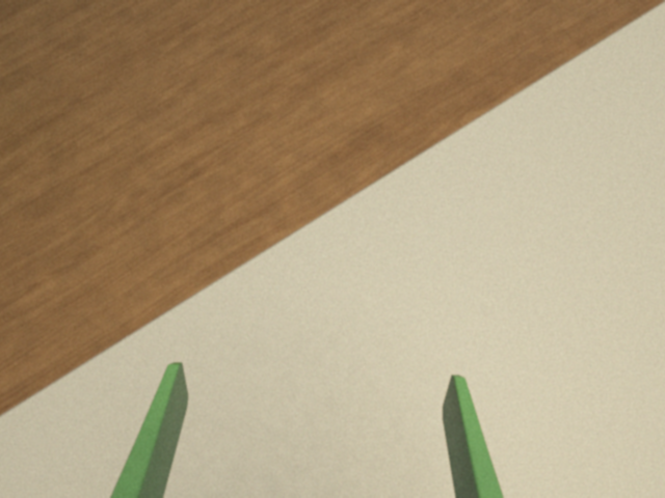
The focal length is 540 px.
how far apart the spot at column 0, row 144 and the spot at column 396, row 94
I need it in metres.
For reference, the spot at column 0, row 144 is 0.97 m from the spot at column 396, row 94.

No need to estimate: it's 0.97 m.

